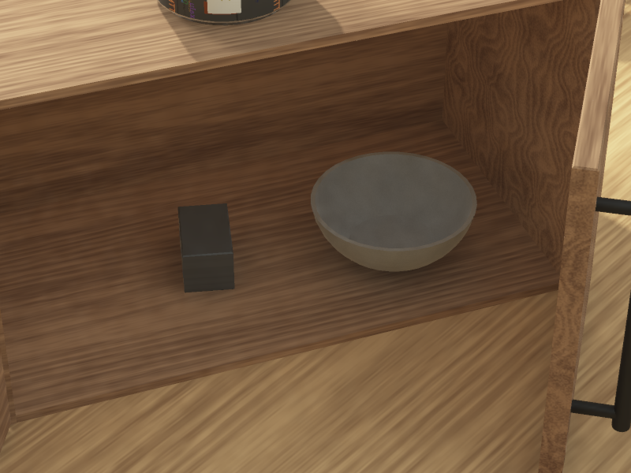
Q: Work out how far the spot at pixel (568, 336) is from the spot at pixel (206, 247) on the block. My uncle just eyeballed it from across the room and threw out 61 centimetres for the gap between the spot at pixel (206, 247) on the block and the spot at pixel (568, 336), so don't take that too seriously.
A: Measured in 3D, the distance from the spot at pixel (206, 247) on the block to the spot at pixel (568, 336) is 29.1 centimetres.
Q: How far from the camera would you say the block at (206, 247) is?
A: The block at (206, 247) is at a depth of 115.5 centimetres.
